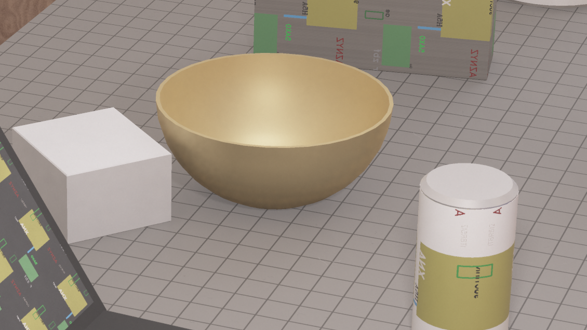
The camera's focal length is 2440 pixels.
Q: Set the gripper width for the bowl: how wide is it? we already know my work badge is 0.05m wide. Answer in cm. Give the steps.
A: Depth ≈ 184.0 cm
Opposite edges: (162, 131), (387, 131)
Apparent span = 387 − 162 = 225 px
Physical span = depth × apparent span / focal length = 184.0 × 225 / 2440 = 17.0 cm
